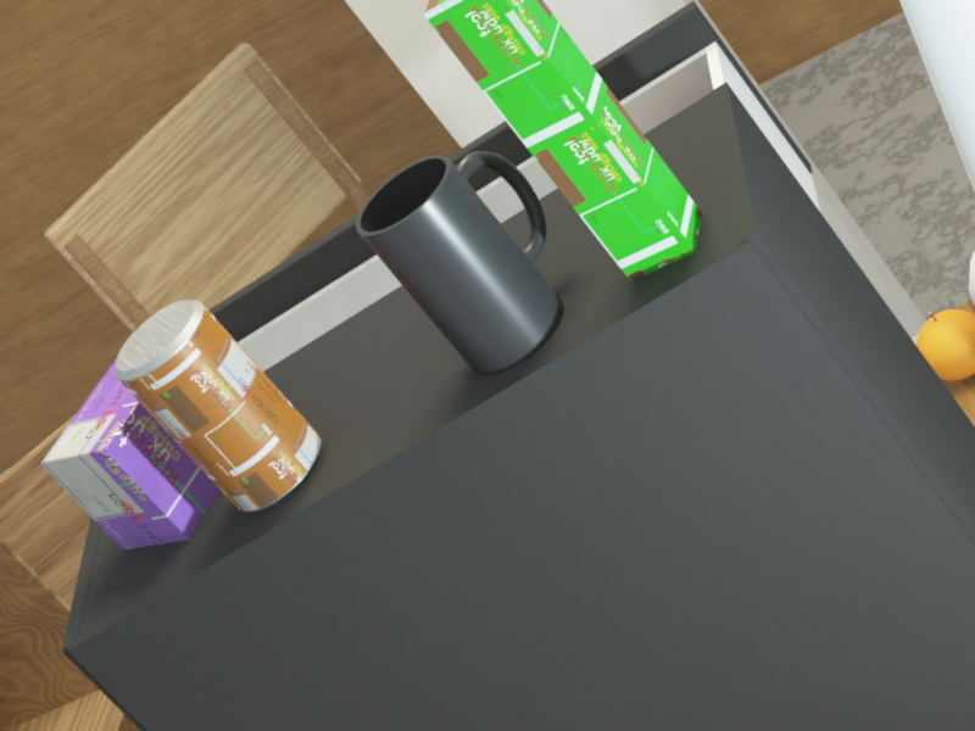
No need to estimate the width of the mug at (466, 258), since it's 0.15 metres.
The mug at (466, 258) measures 0.15 metres across.
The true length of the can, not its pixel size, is 0.16 metres.
